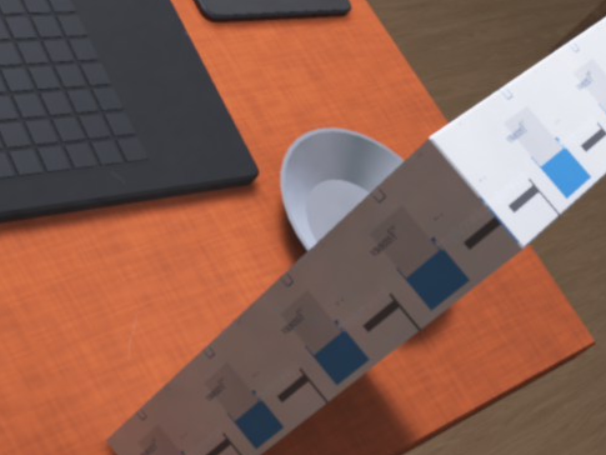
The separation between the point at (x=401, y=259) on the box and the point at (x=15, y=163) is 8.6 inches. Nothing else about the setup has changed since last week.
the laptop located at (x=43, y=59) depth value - 23.7 inches
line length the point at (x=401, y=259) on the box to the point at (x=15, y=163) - 8.6 inches
